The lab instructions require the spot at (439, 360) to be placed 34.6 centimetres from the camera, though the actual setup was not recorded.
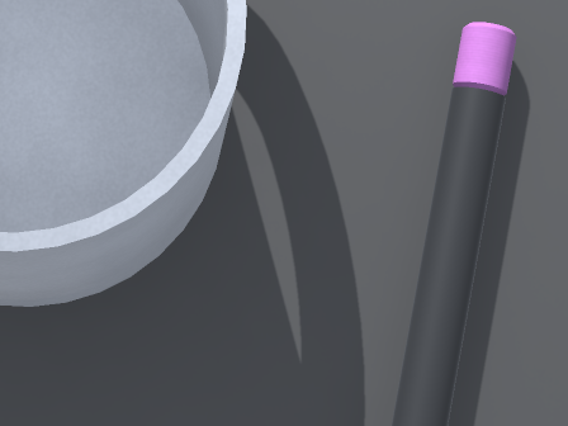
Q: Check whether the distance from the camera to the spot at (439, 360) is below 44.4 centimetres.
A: no
